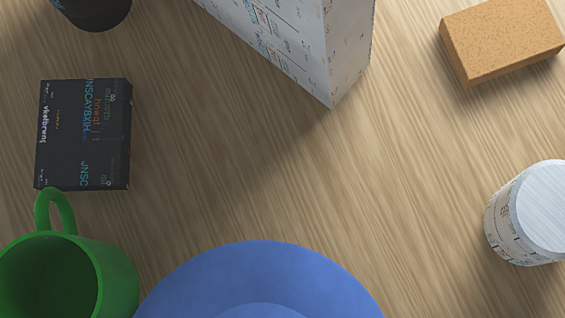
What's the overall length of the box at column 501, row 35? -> 3.5 inches.
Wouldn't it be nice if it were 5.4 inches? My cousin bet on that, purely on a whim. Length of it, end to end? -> Probably 3.5 inches.
